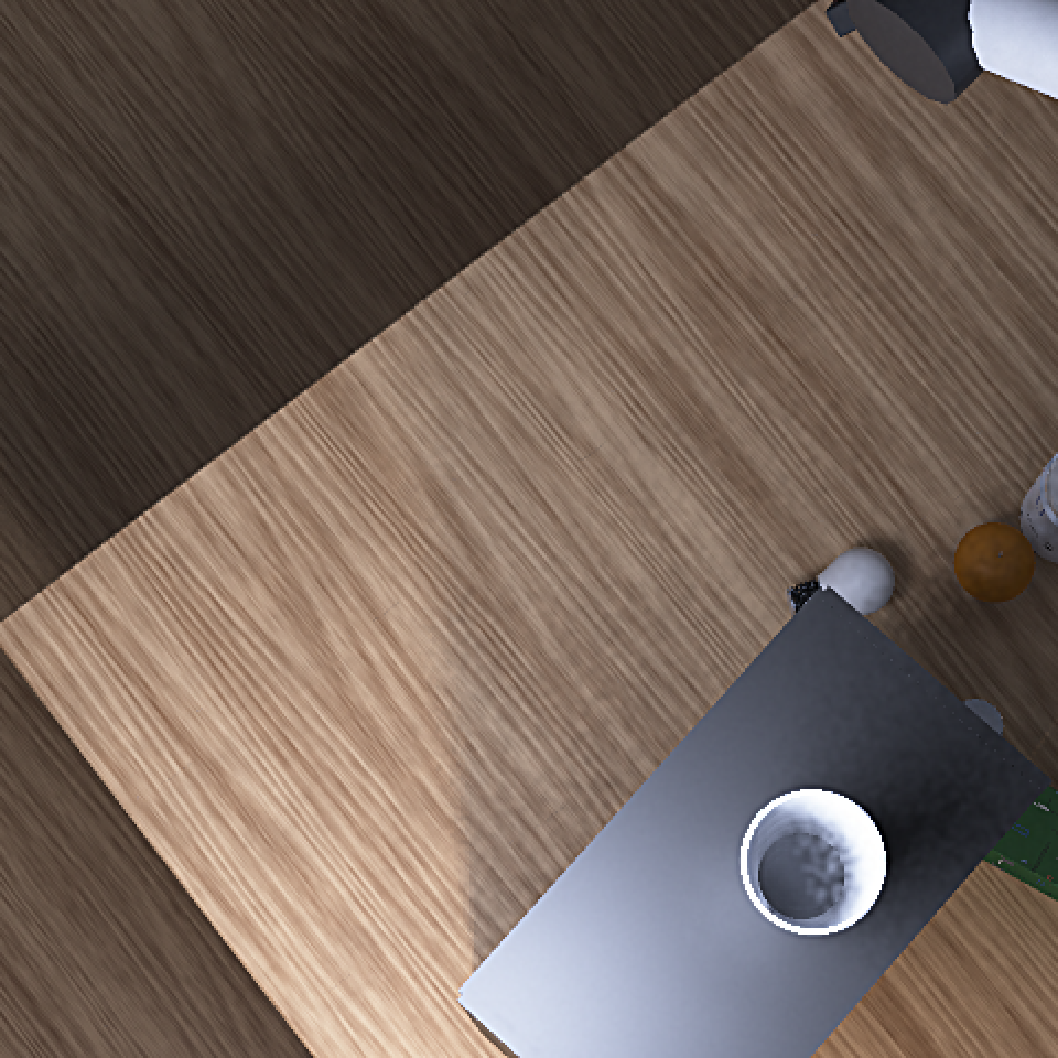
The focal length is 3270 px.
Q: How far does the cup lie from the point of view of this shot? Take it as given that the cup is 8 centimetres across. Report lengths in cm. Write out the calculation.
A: Actual size = 8.0 cm (given)
Endpoints: (762, 811), (863, 912)
Size in the image = sqrt((863 - 762)^2 + (912 - 811)^2) = 143 px
Depth = focal length * actual size / size in the image = 3270 * 8.0 / 143 = 182.9 cm
